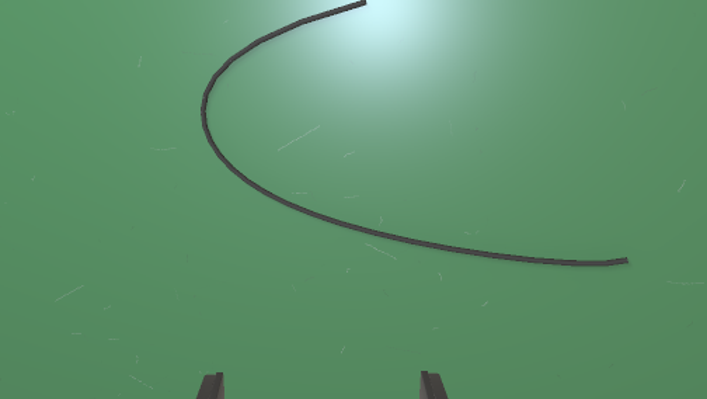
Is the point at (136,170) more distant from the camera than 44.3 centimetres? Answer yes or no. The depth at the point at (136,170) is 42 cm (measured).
no
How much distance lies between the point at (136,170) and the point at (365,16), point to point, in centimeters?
18.3 centimetres
